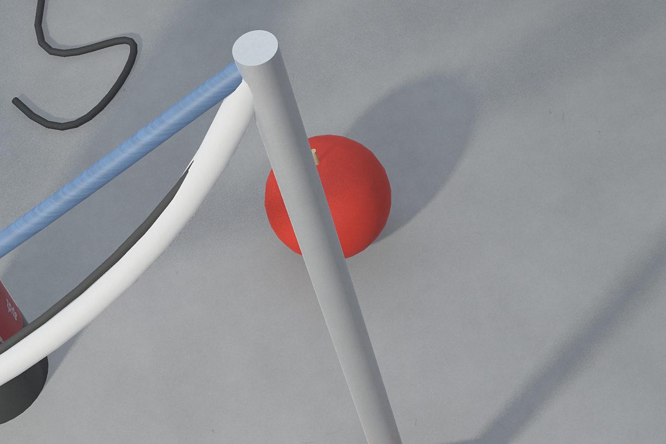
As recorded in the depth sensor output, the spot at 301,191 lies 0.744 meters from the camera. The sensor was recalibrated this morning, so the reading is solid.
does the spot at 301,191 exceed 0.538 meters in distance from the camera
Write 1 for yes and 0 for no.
1
